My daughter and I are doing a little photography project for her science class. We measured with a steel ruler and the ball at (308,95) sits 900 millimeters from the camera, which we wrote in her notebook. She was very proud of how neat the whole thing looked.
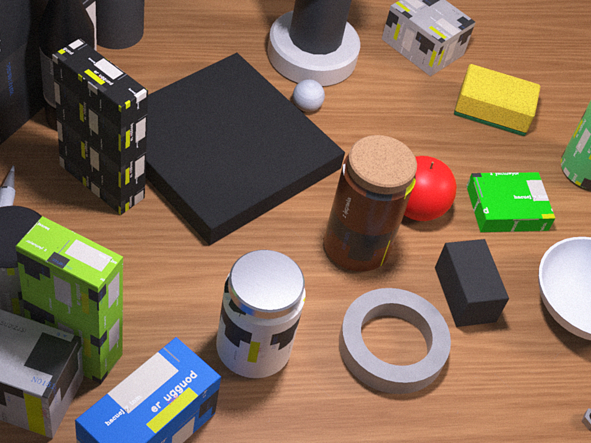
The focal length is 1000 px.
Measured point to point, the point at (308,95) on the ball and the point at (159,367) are 327 millimeters apart.
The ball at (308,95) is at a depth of 900 millimeters.
